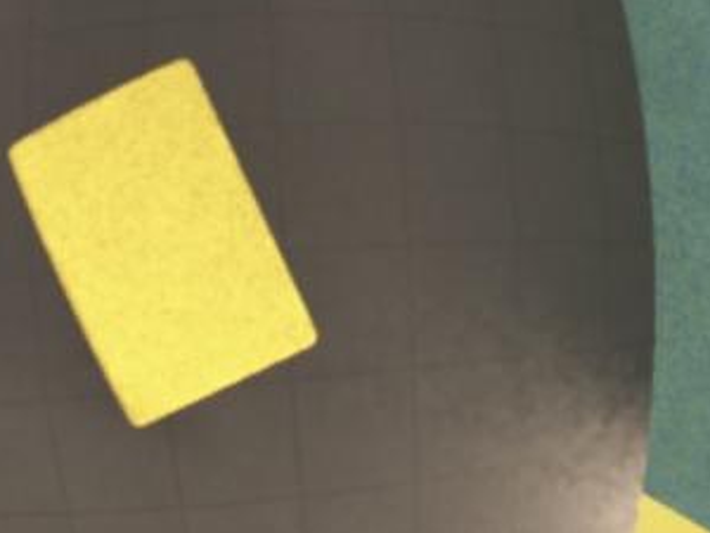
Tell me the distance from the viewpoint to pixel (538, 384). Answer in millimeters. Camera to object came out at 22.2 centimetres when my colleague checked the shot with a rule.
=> 222 mm
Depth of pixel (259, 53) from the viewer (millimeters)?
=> Approximately 197 mm
